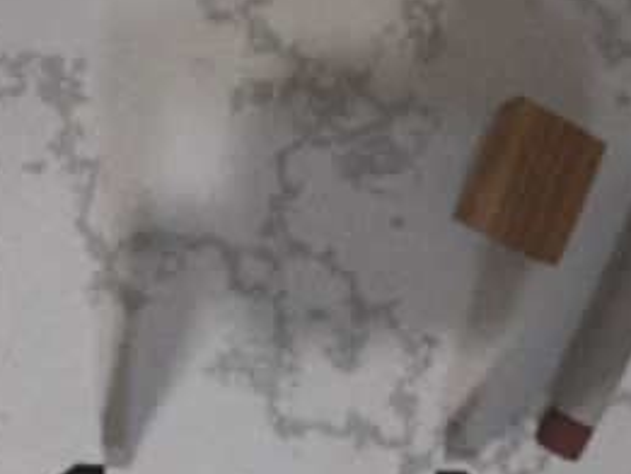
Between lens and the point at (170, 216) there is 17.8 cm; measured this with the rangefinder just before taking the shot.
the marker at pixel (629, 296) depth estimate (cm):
17.2
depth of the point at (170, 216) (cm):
17.8
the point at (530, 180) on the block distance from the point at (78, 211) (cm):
12.4
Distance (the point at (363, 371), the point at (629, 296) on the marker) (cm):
8
